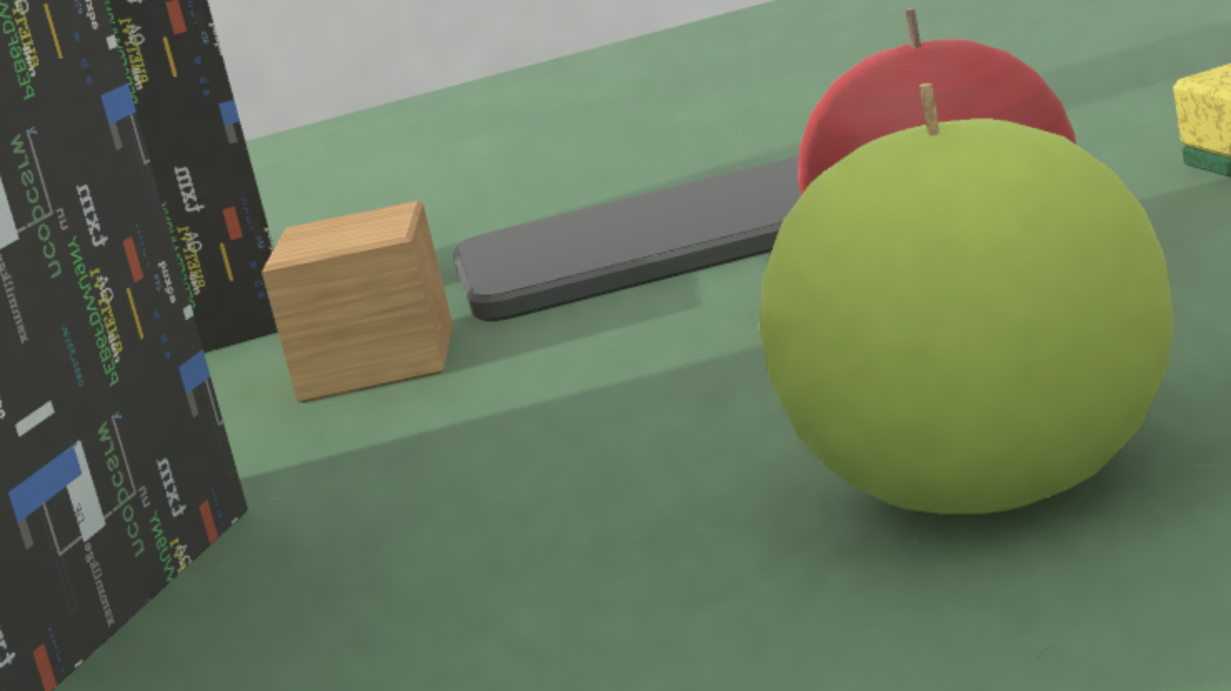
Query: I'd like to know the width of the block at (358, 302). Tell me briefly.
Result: Approximately 4.5 cm.
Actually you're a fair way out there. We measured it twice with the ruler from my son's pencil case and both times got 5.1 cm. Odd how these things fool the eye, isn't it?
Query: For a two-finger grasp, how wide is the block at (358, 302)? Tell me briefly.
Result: 5.1 cm wide.
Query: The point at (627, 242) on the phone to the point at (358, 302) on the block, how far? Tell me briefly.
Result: It comes to 11 cm.
